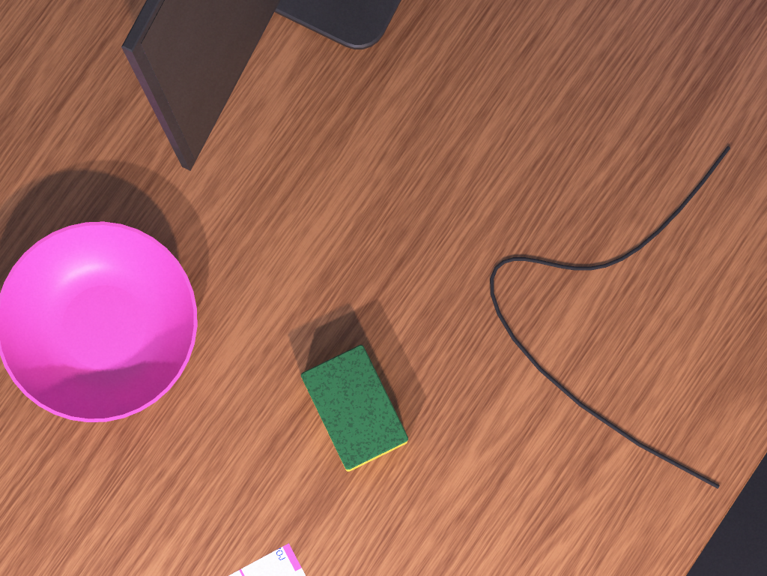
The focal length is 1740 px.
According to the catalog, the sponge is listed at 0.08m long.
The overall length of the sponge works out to 0.08m.
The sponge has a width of 0.05m.
